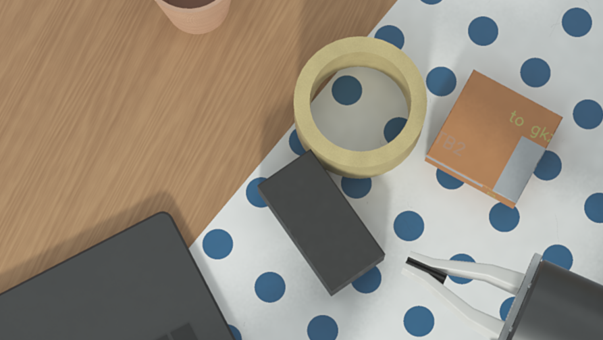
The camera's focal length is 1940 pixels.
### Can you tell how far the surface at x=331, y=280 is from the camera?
1.43 m.

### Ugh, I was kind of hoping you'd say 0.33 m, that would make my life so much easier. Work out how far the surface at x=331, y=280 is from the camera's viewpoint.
1.43 m.

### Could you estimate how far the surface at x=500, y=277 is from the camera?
1.34 m.

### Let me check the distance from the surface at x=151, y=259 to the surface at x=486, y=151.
0.27 m.

